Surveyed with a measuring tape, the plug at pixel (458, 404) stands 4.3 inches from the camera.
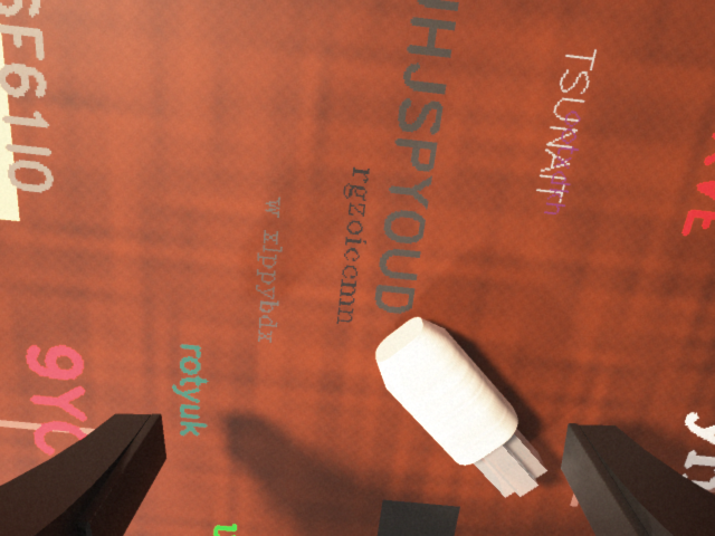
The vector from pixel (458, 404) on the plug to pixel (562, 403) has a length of 1.3 inches.
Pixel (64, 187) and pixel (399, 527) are 4.5 inches apart.
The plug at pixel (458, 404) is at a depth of 4.3 inches.
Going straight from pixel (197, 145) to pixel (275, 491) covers 3.4 inches.
